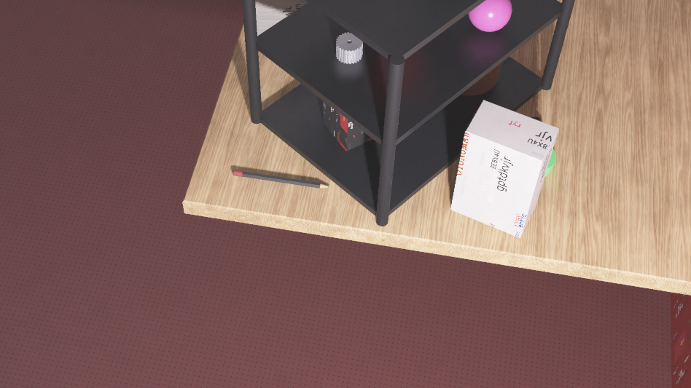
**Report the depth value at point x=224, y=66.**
about 2550 millimeters

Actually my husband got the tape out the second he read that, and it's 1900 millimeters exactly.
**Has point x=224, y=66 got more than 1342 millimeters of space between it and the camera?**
yes

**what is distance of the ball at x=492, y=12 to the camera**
about 971 millimeters

